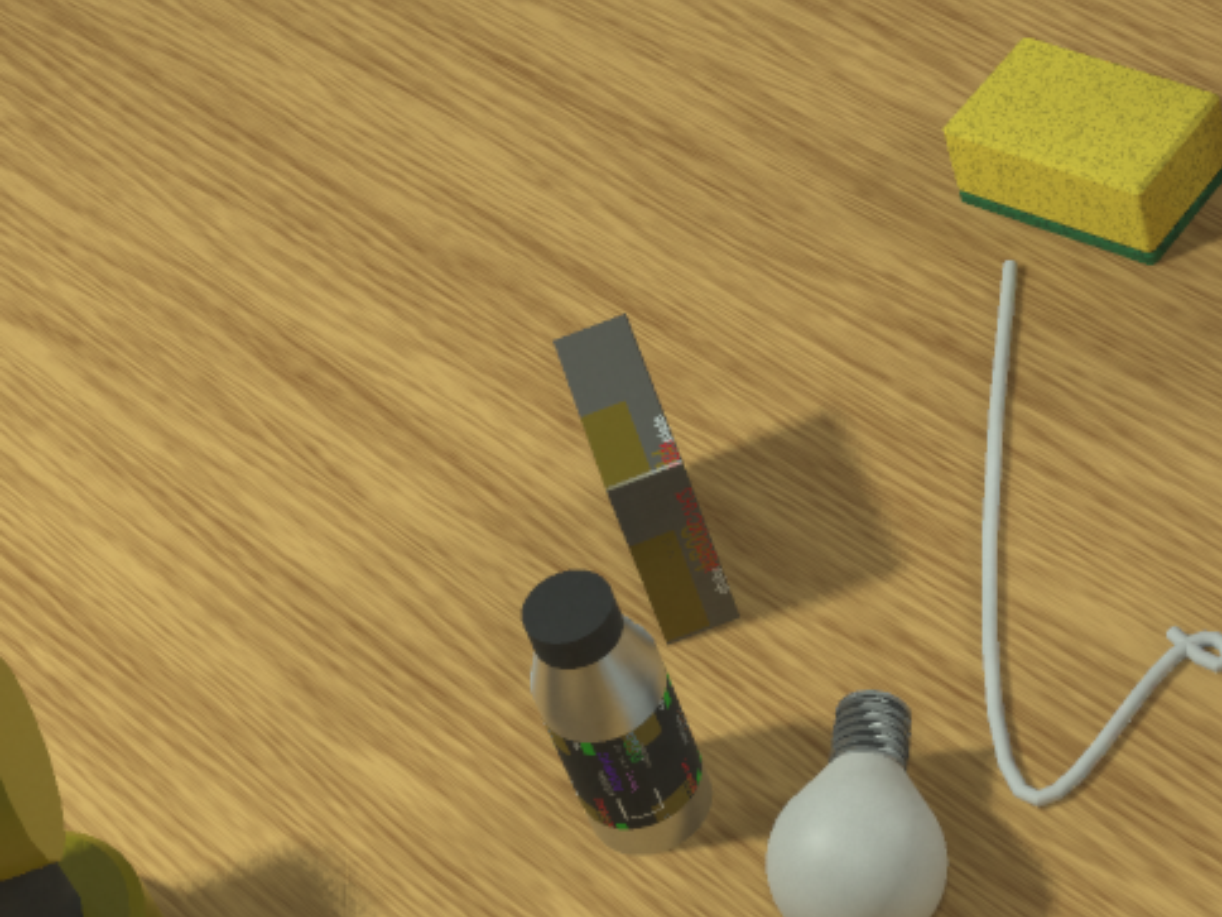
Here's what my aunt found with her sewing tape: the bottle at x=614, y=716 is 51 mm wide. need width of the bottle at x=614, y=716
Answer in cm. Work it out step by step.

True span = 5.1 cm (from the question)
There's nothing to calculate: the width is 5.1 cm.
